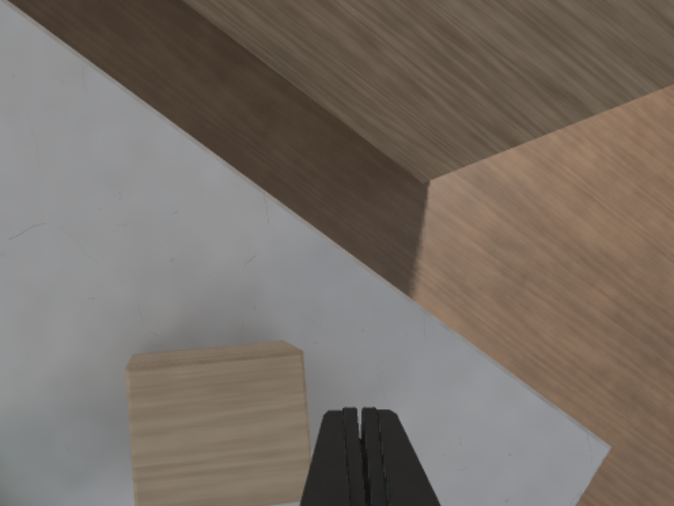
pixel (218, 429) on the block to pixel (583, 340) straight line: 98.1cm
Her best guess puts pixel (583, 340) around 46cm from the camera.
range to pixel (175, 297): 30.5cm
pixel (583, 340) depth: 115.3cm
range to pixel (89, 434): 29.7cm
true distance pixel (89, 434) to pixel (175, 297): 6cm
